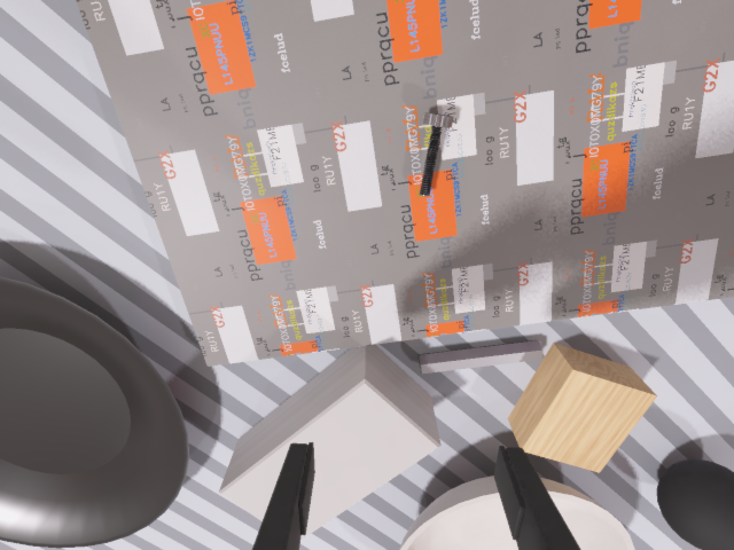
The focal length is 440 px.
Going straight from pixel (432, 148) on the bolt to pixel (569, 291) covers 81 millimetres.
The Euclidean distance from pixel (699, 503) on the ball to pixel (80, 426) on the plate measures 287 millimetres.
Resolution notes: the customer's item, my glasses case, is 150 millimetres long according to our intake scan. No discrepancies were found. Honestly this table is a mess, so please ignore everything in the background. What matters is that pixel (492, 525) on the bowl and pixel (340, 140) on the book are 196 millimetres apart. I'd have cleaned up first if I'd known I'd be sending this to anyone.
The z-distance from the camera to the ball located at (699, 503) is 177 millimetres.
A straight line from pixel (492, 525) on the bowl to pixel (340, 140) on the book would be 196 millimetres long.
